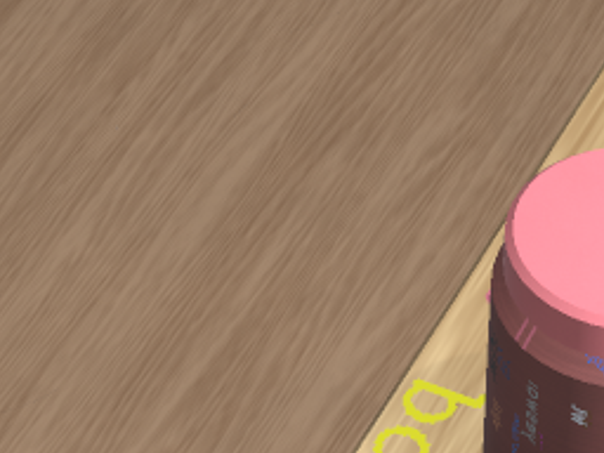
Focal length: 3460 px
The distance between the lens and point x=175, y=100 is 221 cm.
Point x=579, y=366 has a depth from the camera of 86 cm.
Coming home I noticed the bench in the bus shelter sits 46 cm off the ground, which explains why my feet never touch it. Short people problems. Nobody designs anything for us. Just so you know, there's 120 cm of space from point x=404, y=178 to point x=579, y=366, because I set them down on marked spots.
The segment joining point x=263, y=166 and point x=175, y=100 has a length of 8 cm.
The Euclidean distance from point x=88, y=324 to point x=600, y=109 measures 98 cm.
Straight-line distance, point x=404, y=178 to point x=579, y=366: 120 cm.
